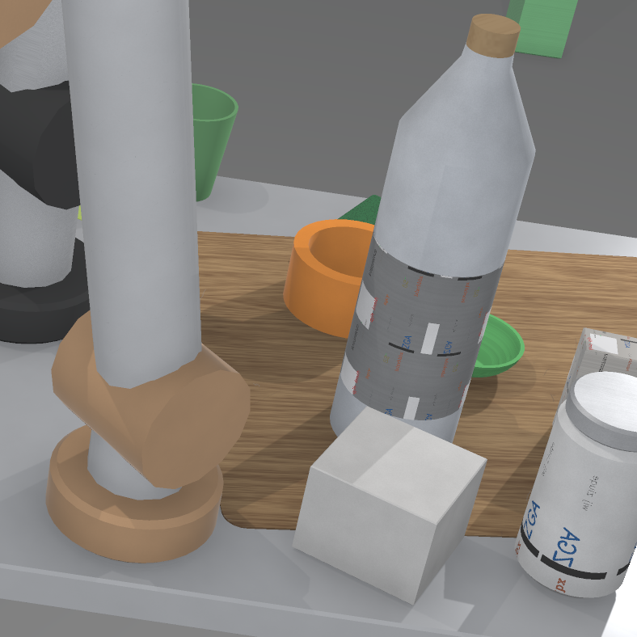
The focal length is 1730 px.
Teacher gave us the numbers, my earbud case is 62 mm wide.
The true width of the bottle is 86 mm.
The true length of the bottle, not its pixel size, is 279 mm.
